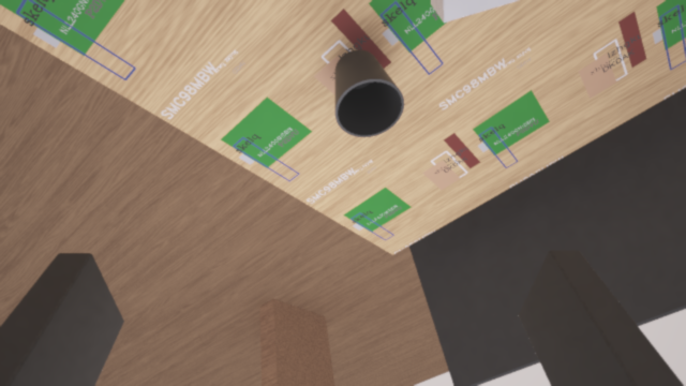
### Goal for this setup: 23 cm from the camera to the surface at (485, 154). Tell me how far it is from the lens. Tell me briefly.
The depth is 66.3 cm.

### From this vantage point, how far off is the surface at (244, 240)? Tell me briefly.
It's roughly 227.6 cm from the lens.

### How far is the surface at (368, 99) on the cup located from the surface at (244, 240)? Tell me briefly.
It comes to 190 cm.

